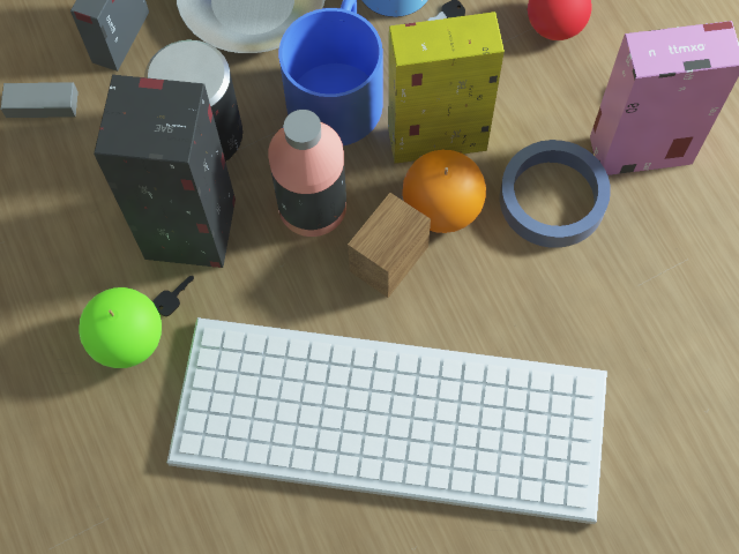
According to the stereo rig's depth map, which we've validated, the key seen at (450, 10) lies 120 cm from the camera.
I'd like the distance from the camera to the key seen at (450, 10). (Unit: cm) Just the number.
120
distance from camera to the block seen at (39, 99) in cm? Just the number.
114.8
